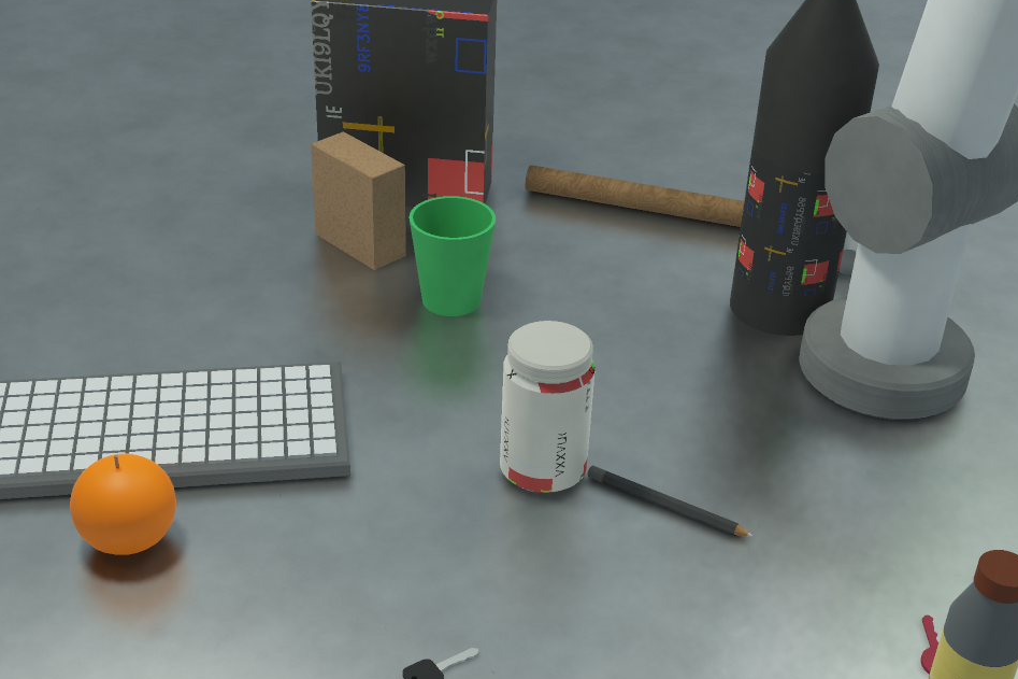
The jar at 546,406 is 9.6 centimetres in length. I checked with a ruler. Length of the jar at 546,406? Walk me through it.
True size ≈ 9.6 cm, as given
No estimate is needed, so the answer is 9.6 cm.
